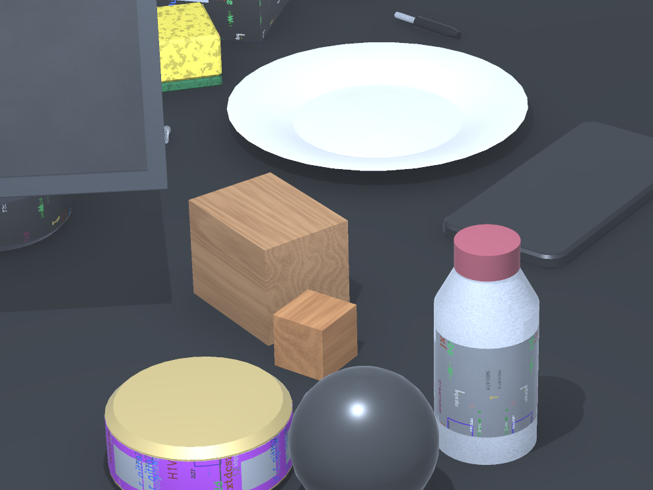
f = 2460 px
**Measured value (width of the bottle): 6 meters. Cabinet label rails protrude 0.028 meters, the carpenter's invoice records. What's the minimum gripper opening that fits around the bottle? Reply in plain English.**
Roughly 0.047 meters. The 6 meters figure must have the wrong number or unit.

